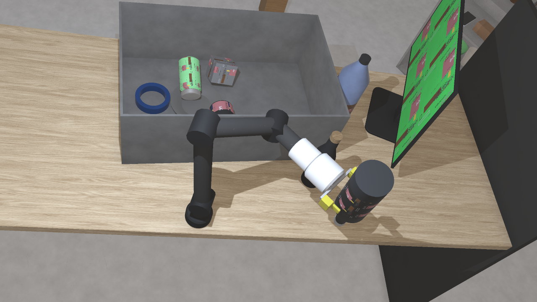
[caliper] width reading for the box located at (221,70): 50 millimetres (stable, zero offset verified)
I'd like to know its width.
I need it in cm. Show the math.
Actual span = 5.0 cm (your figure)
There's nothing to calculate: the width is 5.0 cm.
